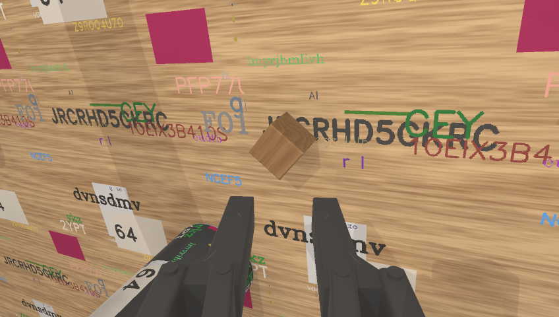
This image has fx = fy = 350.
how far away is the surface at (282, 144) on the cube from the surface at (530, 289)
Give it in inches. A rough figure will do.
6 in
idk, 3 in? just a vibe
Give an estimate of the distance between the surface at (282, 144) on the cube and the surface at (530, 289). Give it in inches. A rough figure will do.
6 in
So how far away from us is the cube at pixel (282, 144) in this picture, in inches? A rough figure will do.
7 in
